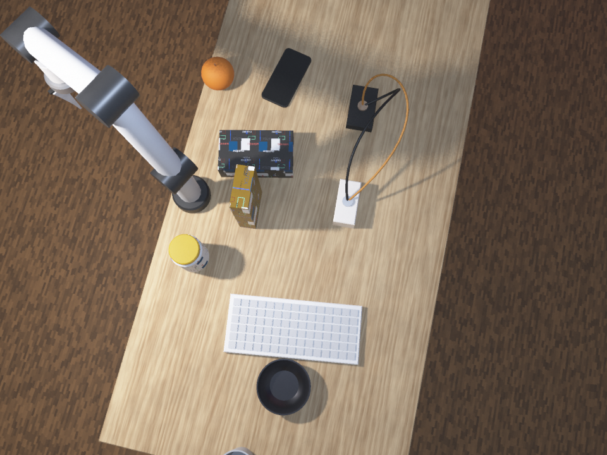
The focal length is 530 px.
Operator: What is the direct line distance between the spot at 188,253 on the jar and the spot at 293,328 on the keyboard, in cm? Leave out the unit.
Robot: 28.9
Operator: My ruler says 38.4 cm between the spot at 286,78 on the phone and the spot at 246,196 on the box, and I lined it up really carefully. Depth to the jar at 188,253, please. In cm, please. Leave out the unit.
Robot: 106.5
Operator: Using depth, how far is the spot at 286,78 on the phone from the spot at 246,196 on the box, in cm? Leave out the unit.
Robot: 38.4
